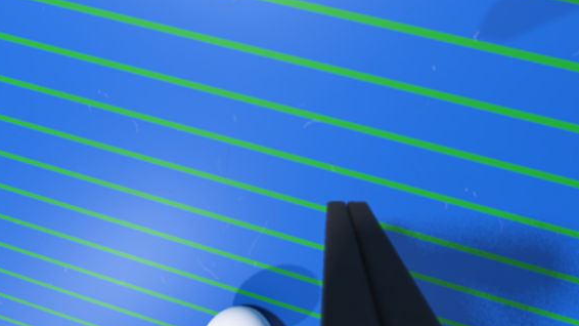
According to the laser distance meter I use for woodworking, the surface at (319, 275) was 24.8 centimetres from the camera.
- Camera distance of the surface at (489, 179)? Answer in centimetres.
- The camera is 20.5 centimetres from the surface at (489, 179).
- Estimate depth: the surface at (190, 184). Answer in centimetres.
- 24 centimetres from the camera.
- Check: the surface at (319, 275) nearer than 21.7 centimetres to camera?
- No
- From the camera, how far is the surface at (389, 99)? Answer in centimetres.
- 19.9 centimetres.
